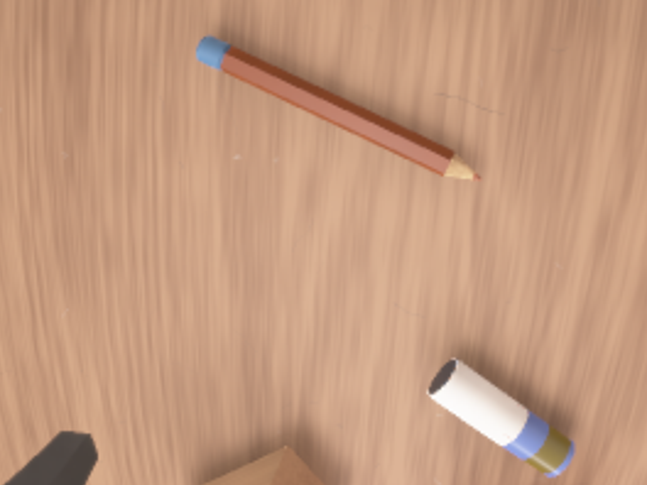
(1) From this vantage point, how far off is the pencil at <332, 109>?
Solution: ~0.181 meters.
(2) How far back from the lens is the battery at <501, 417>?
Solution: ~0.197 meters.
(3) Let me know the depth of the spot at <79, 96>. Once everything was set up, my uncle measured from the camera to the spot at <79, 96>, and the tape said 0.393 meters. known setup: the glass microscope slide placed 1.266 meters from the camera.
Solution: 0.393 meters.
